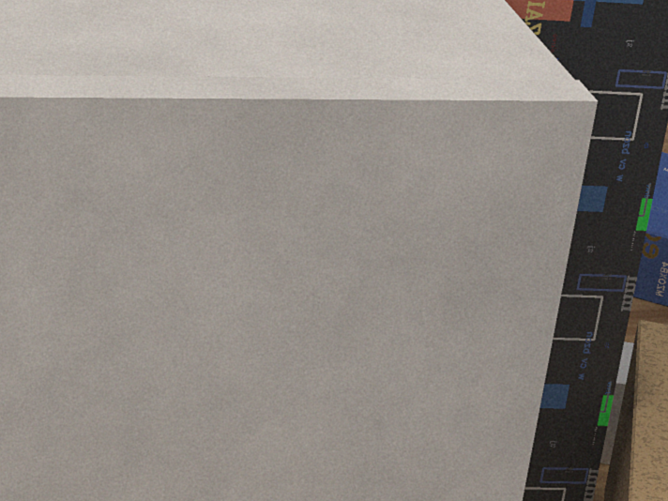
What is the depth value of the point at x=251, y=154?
32 inches

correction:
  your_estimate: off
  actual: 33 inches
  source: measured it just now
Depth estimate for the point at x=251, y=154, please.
33 inches

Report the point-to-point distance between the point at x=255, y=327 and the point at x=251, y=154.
1.9 inches

